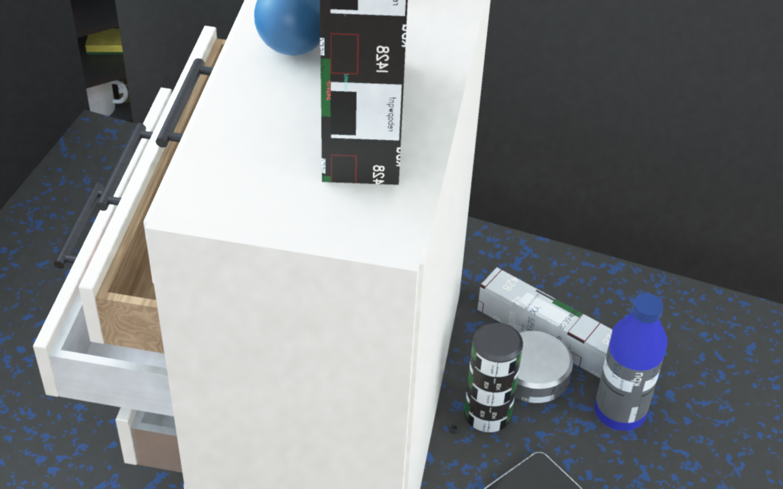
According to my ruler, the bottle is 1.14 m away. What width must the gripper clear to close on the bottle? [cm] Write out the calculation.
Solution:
Distance = 114.0 cm (your figure)
Edge pixels: (606, 355), (660, 368)
Apparent size = sqrt((660 - 606)^2 + (368 - 355)^2) = 56 px
Focal length: about 1280 px
Real size = distance * apparent size / focal length = 114.0 * 56 / 1280 = 5.0 cm
